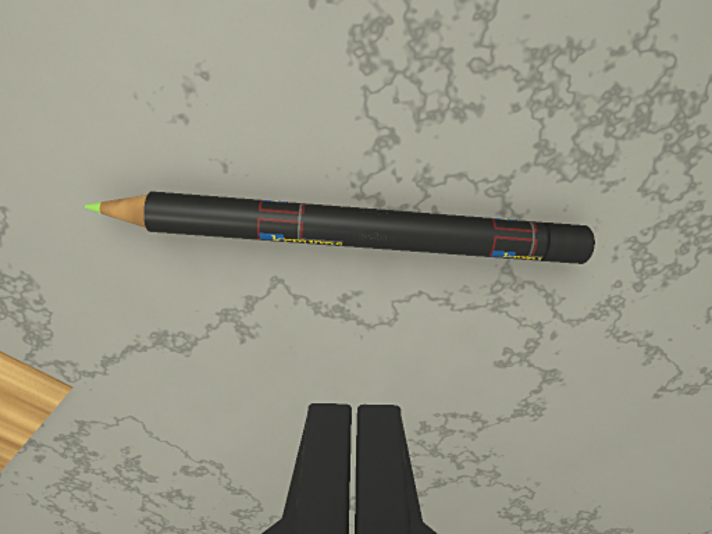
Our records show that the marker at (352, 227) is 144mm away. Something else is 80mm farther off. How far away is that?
224mm.
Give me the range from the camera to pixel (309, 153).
~143mm.
